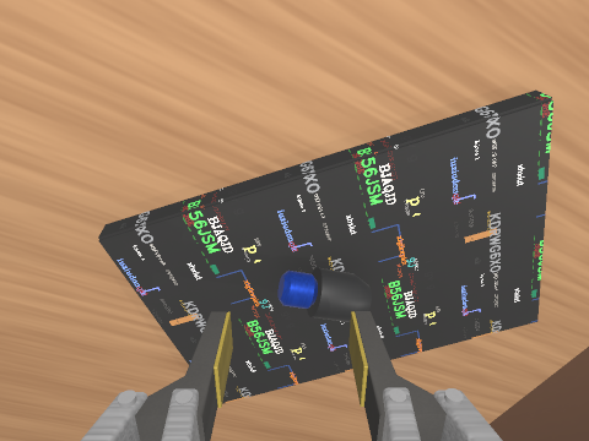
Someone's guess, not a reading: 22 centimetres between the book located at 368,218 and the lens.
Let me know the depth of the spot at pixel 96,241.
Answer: Approx. 16.5 centimetres.
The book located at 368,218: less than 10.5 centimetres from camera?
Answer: No.
